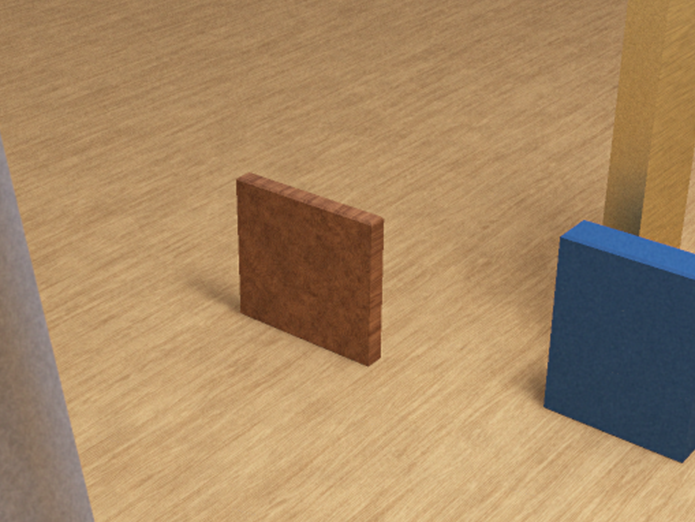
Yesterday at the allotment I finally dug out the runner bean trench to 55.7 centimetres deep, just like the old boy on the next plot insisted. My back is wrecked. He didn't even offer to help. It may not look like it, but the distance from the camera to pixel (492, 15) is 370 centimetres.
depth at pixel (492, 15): 370 centimetres
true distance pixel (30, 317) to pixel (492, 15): 365.2 centimetres
